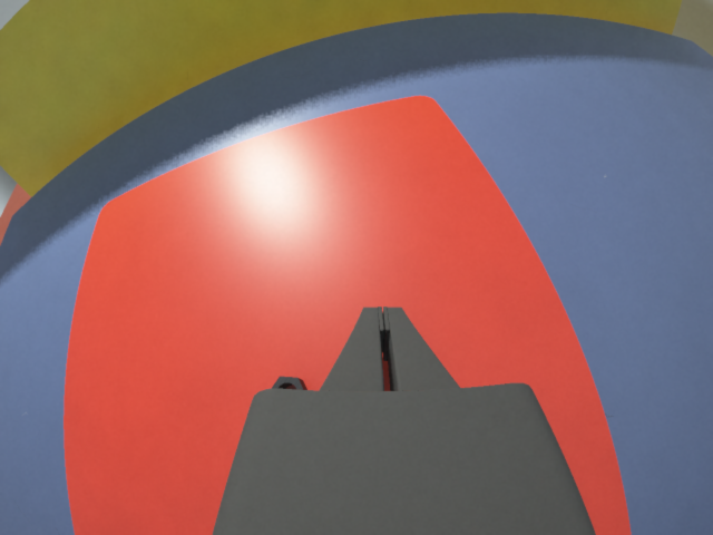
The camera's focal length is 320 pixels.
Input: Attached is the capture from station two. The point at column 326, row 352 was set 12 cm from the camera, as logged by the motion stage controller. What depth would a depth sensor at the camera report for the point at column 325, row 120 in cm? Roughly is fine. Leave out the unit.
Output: 19
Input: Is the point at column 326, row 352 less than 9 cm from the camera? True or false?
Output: False
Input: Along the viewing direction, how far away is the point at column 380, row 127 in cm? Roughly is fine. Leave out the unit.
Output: 18
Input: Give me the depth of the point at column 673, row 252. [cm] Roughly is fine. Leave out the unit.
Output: 11
